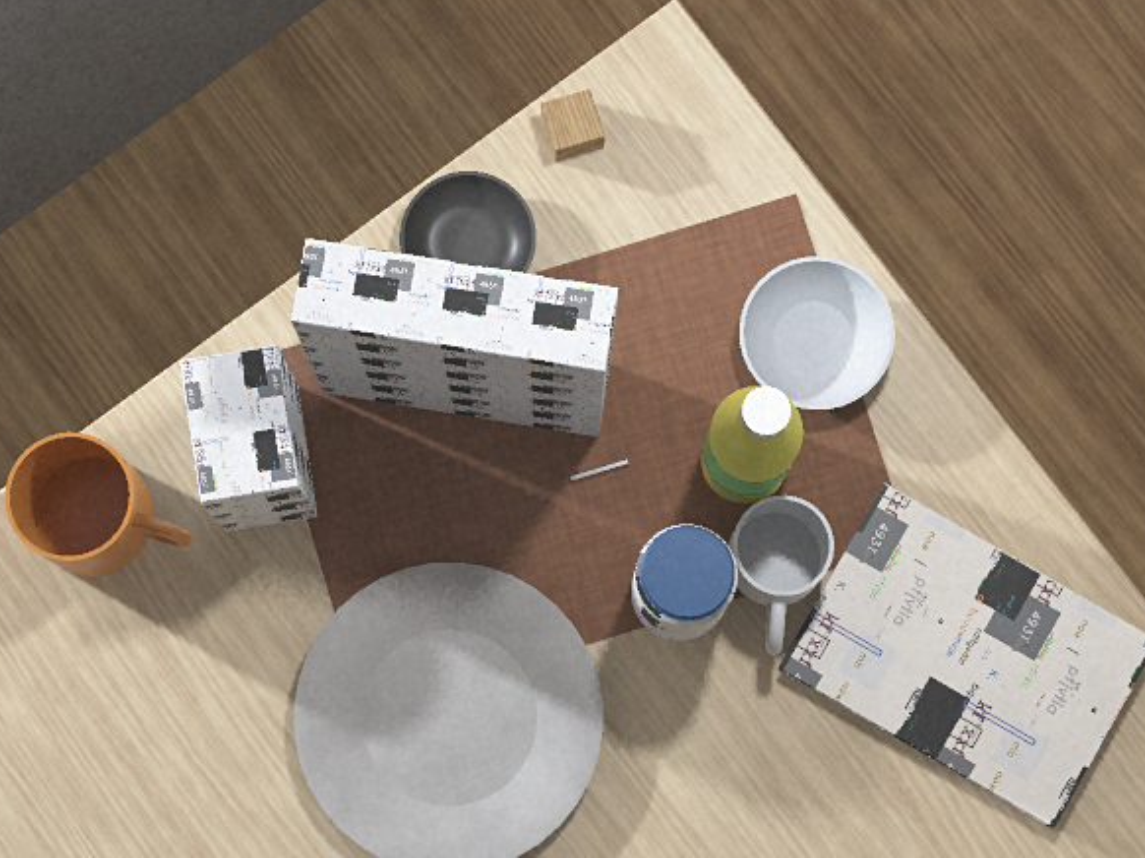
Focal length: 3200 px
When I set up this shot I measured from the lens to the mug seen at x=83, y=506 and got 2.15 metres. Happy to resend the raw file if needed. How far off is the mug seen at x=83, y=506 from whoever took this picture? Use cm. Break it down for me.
Depth = 215.0 cm (given)
So the depth is 215.0 cm.
